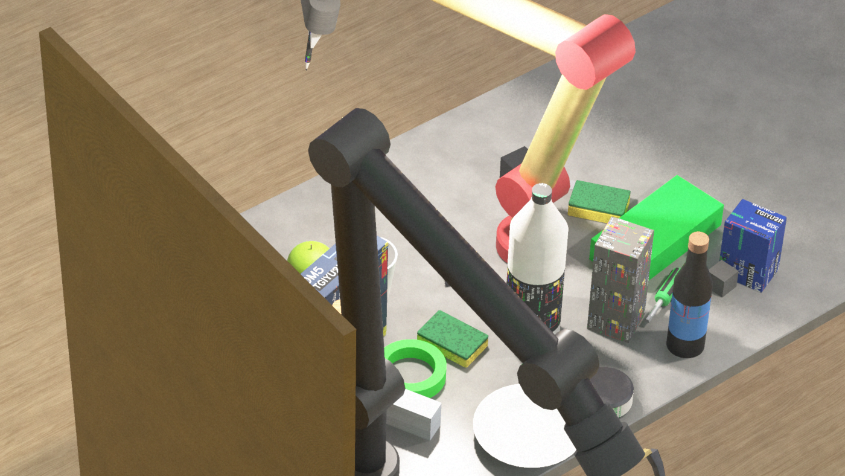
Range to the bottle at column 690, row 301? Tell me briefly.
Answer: Measured from the camera, the bottle at column 690, row 301 is 4.29 m away.
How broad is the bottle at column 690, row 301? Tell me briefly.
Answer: Edge to edge, the bottle at column 690, row 301 spans 0.06 m.
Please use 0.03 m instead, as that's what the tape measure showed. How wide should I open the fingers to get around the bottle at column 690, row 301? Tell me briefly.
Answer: In reality, the bottle at column 690, row 301 is 0.03 m wide.
